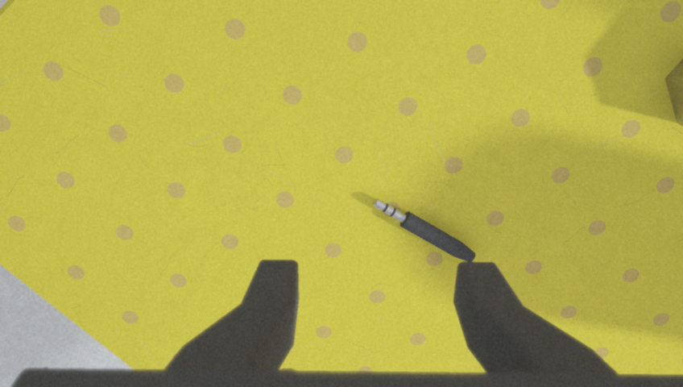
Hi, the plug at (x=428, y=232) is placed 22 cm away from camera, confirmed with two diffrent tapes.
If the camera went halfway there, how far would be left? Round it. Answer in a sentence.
Going by the figure you gave, it's 11 cm.

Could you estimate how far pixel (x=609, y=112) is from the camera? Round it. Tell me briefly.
Depth: 21 cm.

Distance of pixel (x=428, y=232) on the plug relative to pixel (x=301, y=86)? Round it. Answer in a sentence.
It comes to 7 cm.

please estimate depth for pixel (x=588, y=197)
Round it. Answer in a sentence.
That's 22 cm.

